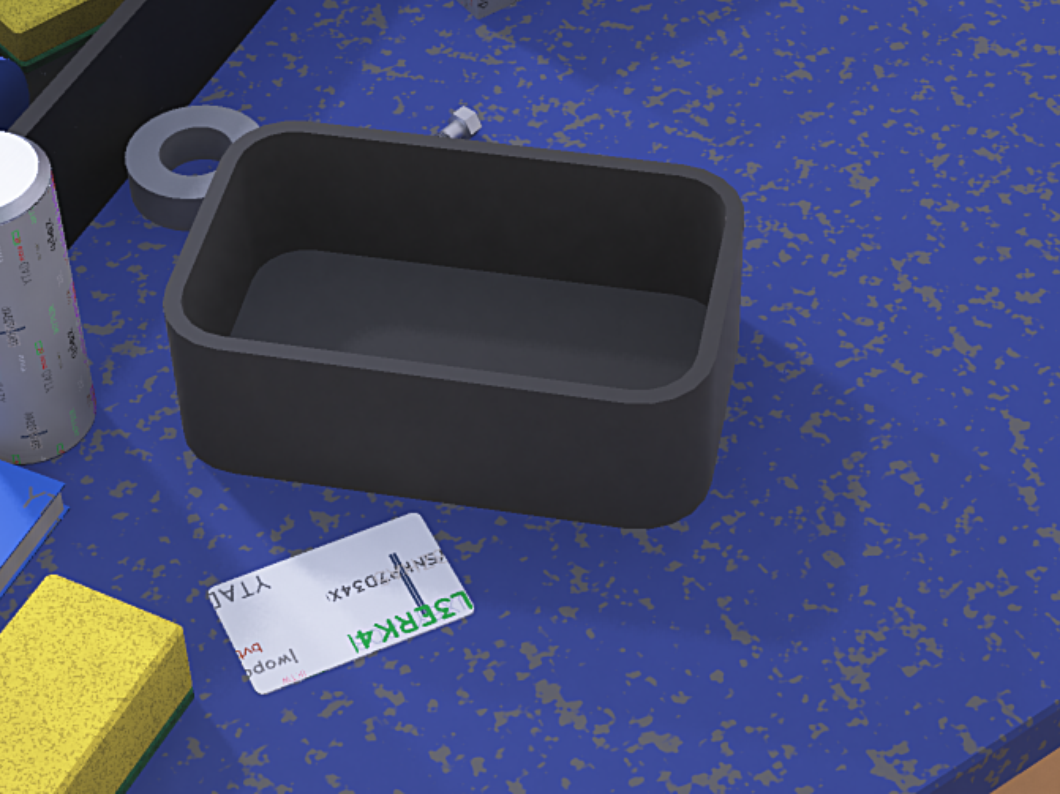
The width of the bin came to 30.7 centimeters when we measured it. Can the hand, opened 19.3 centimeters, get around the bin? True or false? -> False.
